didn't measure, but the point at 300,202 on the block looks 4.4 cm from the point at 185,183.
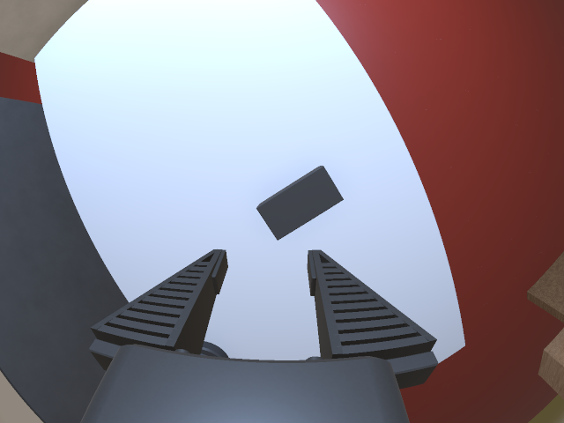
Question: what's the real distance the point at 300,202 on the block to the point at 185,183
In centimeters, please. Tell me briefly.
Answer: Estimated: 16.7 cm.

